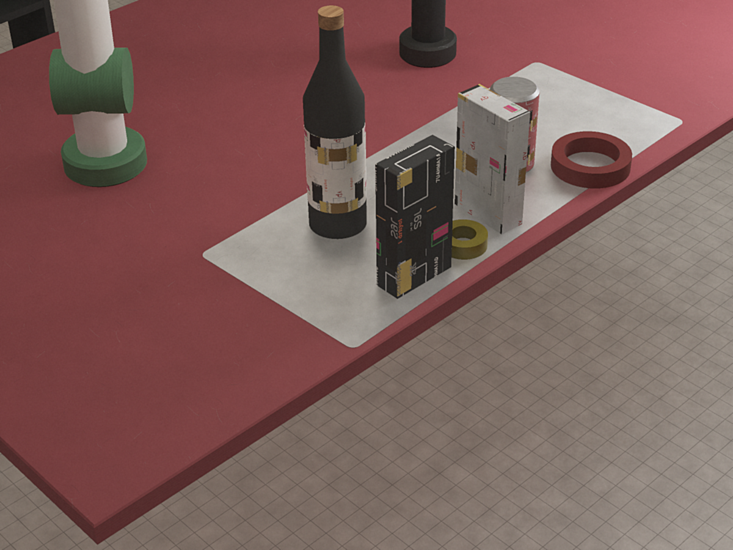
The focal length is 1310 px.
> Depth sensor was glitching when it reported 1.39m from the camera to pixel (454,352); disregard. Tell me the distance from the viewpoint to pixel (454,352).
2.89m.
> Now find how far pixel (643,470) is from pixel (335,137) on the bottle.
1.28m.
